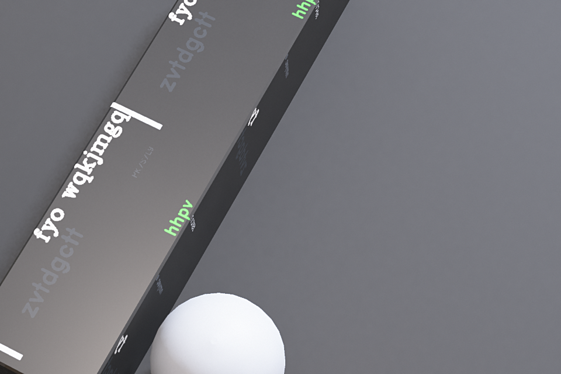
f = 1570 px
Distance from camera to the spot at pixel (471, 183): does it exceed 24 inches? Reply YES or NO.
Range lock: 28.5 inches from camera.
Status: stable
YES

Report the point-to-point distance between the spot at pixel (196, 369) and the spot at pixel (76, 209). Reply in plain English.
I get 3.4 inches.

